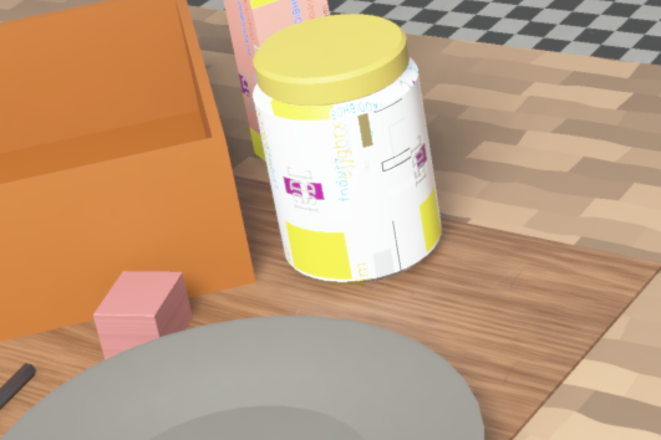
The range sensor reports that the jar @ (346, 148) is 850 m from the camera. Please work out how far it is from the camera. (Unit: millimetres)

I think there's been a mix-up: it looks like 849 millimeters, not 850 m.

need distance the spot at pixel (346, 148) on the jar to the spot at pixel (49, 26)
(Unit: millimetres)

272 millimeters

